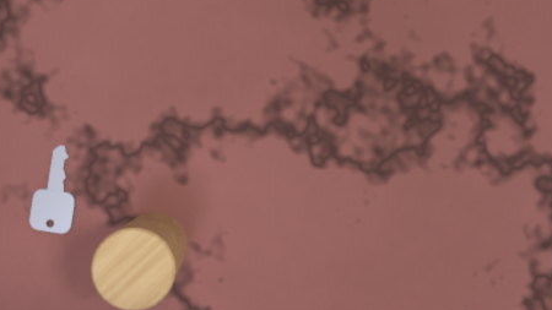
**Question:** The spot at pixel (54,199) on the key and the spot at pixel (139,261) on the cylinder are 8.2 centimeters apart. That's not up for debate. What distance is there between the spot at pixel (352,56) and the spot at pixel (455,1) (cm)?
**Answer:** about 6.1 centimeters

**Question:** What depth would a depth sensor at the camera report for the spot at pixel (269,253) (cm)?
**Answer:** about 27.6 centimeters

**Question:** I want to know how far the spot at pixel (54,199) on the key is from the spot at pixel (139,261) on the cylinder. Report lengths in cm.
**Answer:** 8.2 centimeters

